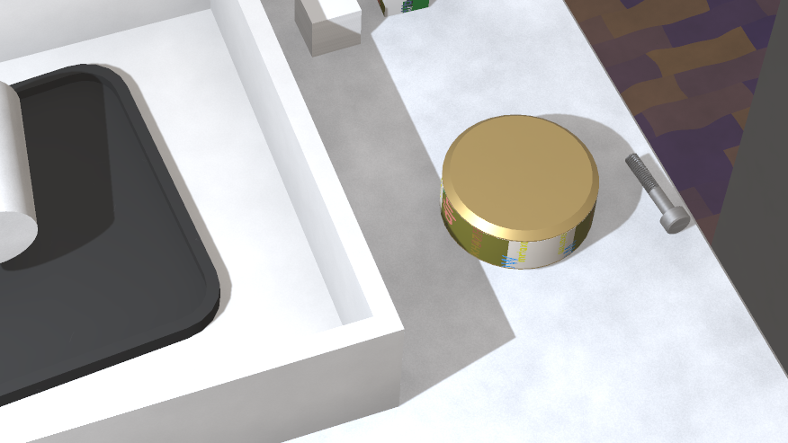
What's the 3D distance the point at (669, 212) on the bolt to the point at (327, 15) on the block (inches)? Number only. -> 8.9
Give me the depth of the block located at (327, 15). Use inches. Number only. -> 44.6
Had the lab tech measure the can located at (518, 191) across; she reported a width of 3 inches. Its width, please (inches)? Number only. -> 3
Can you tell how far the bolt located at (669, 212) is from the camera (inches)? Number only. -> 38.3
